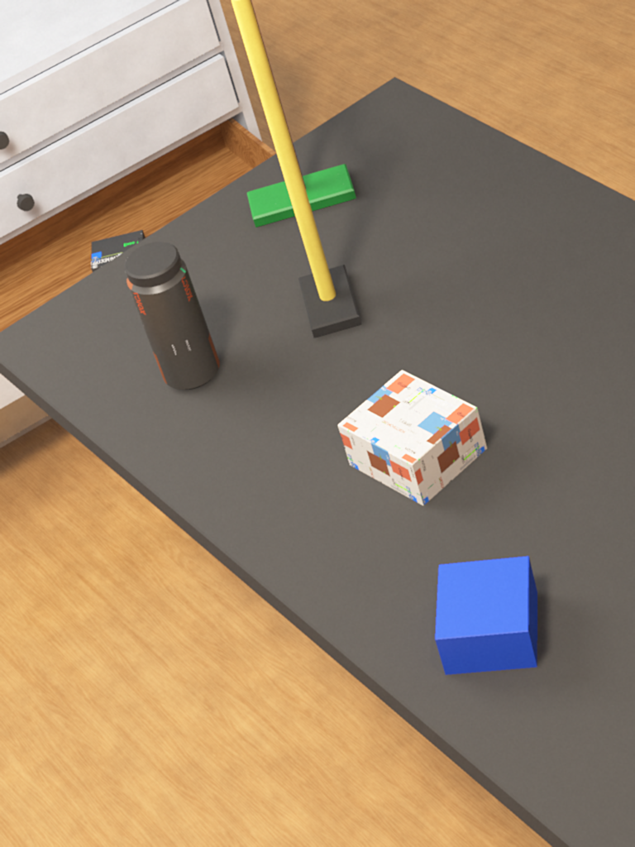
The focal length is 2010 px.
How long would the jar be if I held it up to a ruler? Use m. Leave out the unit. 0.16
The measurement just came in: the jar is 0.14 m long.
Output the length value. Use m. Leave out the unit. 0.14
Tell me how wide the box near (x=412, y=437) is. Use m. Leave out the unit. 0.1
